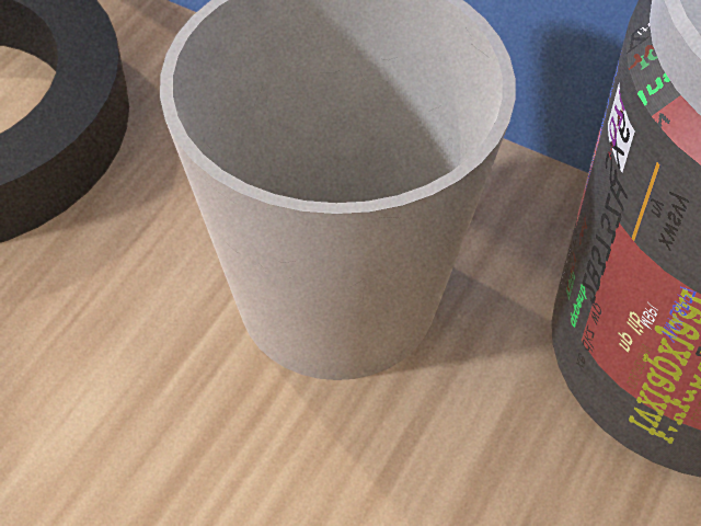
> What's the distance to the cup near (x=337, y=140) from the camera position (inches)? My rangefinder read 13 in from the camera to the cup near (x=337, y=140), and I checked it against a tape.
13 in
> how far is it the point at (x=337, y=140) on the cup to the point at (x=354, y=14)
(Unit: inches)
about 1.7 in
